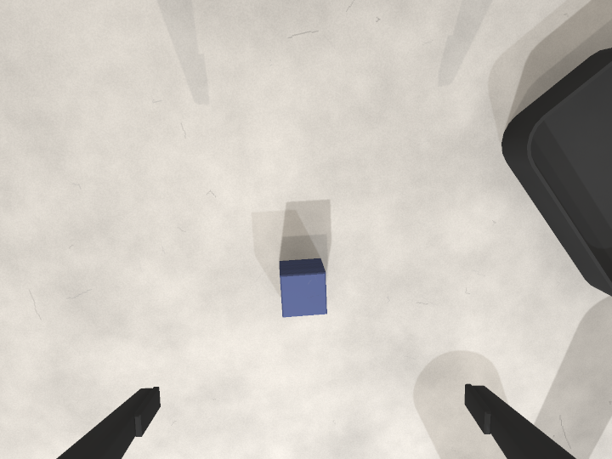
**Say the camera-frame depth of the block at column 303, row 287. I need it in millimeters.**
Approximately 239 mm.

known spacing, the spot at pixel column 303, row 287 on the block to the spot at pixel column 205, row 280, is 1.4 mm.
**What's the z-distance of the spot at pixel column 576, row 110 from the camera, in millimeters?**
I'd say 249 mm.

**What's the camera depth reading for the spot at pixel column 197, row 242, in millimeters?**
It's roughly 255 mm from the lens.

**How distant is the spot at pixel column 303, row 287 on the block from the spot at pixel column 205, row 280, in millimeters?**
That 1.4 mm doesn't fit this picture. I'd estimate 64 mm.

